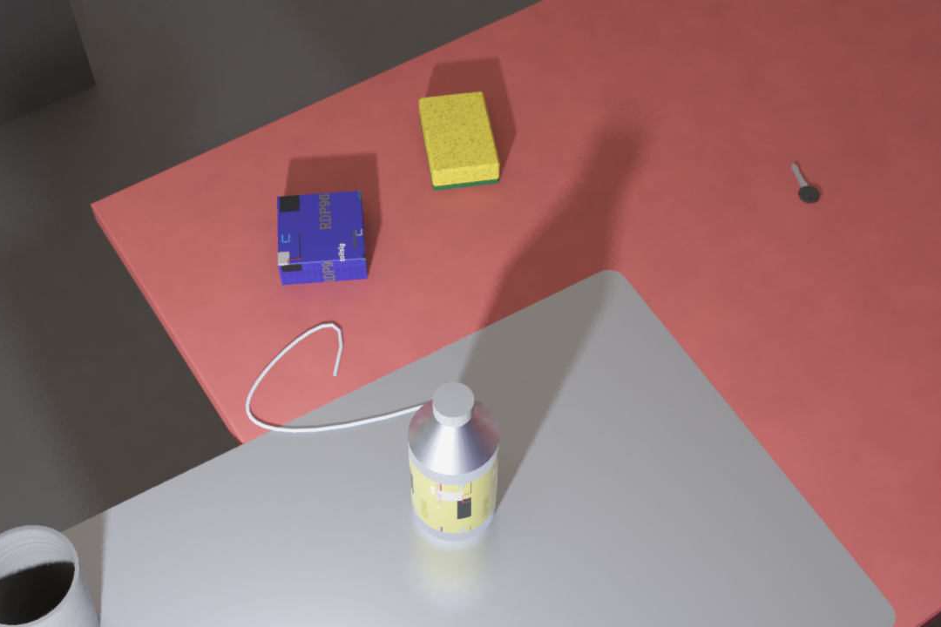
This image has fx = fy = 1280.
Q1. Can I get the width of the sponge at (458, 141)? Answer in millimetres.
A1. 67

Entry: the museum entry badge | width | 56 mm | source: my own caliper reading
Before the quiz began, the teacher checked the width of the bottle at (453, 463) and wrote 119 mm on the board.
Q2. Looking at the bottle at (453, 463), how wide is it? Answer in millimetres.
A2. 119

